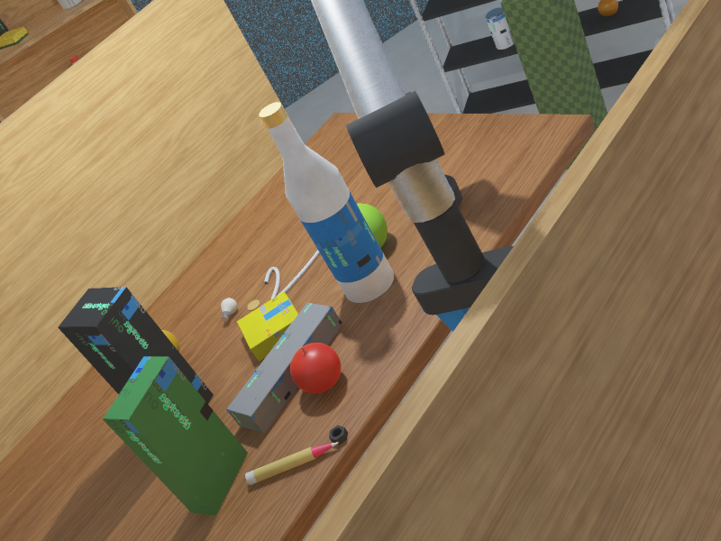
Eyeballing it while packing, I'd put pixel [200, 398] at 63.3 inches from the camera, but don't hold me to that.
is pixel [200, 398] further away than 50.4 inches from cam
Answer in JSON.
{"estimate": false}
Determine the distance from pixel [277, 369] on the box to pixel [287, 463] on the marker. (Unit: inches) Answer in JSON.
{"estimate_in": 5.6}
